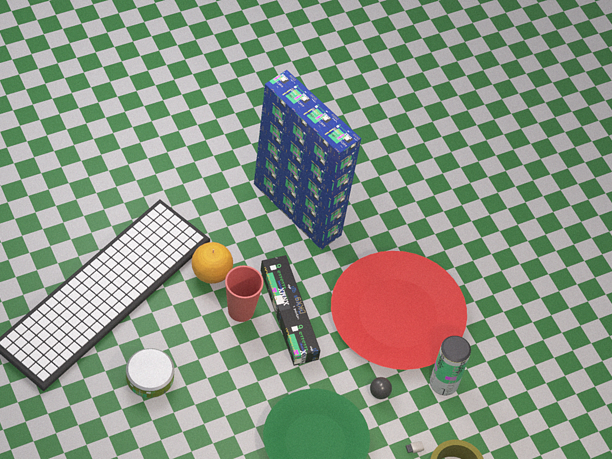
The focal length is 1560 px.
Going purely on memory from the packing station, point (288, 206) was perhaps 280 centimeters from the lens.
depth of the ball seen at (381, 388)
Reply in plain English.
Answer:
The camera is separated from the ball seen at (381, 388) by 278 centimeters.
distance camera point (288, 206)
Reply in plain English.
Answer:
The distance from the camera to point (288, 206) is 297 centimeters.
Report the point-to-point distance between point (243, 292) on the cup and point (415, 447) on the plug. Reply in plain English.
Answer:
Between point (243, 292) on the cup and point (415, 447) on the plug, the distance is 43 centimeters.
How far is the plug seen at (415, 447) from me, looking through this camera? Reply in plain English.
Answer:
The depth of the plug seen at (415, 447) is 275 centimeters.
